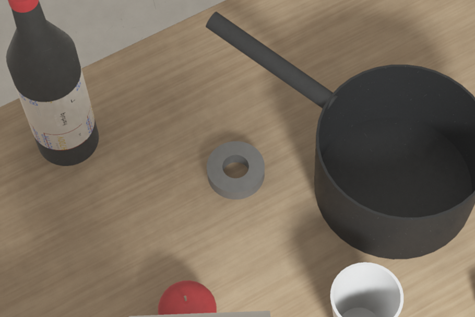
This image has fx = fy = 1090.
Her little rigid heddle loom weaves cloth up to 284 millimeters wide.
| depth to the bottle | 1167 millimeters. |
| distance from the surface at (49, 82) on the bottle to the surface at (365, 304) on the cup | 429 millimeters. |
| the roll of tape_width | 69 millimeters. |
